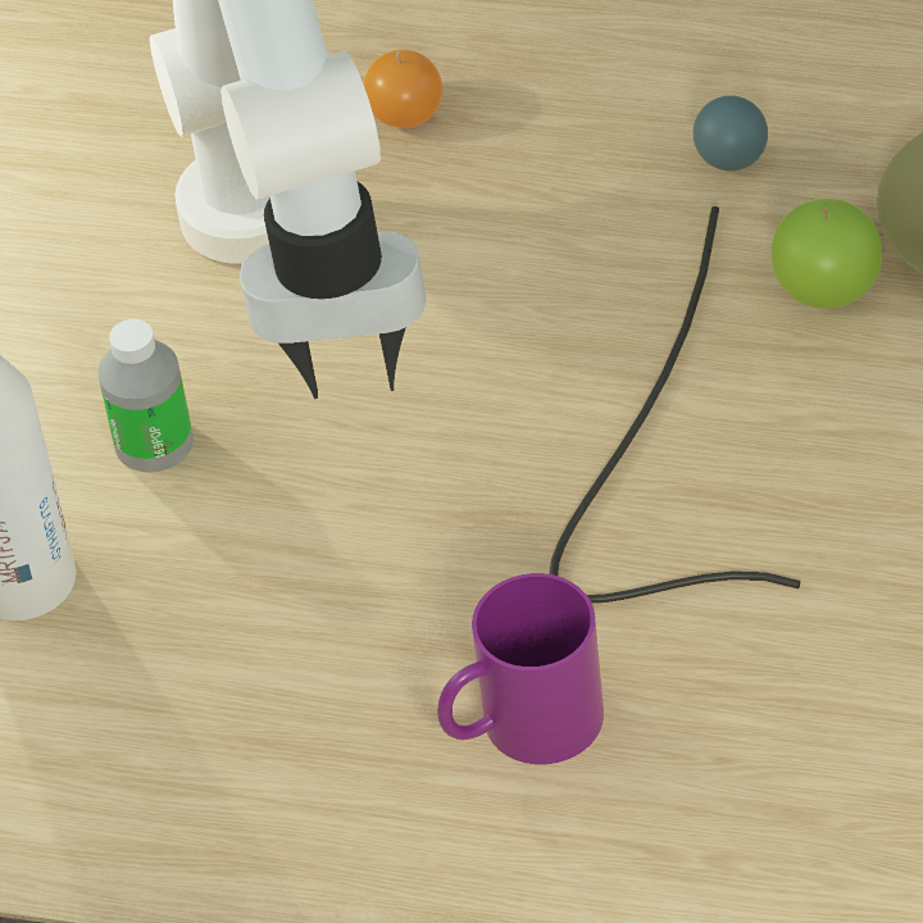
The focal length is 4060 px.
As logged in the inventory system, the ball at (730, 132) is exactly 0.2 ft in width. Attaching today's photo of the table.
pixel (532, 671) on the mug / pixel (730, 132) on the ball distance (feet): 2
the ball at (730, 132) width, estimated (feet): 0.2
